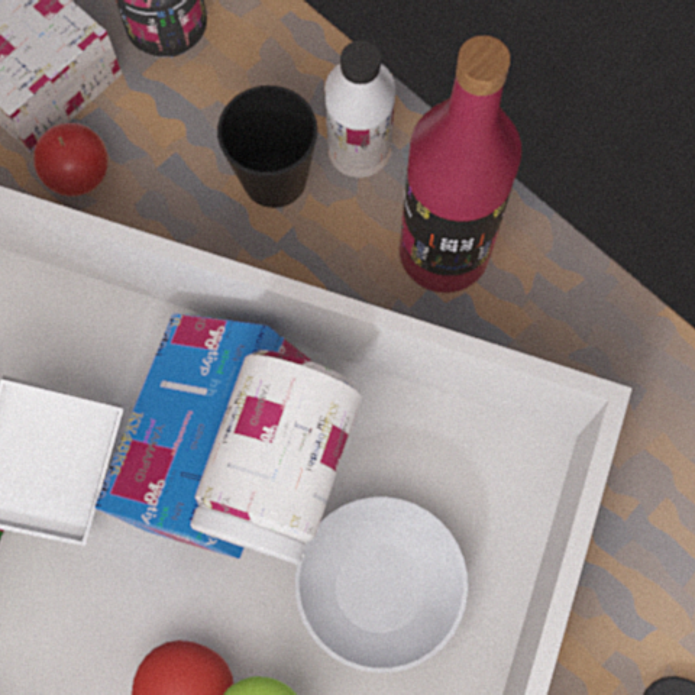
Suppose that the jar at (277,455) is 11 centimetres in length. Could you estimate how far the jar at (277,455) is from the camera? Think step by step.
Actual size = 11.0 cm (given)
Opposite edges: (244, 546), (307, 361)
Size in the image = √((307 - 244)² + (546 - 361)²) = 195 px
Focal length ≈ 1140 px
Depth = focal length × actual size / size in the image = 1140 × 11.0 / 195 = 64.3 cm
